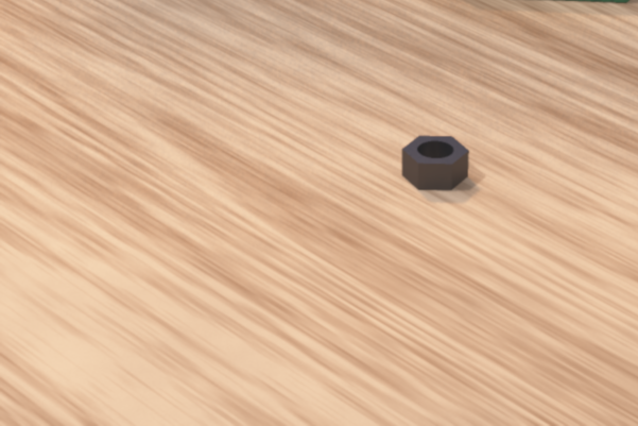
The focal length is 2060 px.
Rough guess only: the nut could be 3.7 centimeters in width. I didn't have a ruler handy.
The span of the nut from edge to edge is 2.9 centimeters.
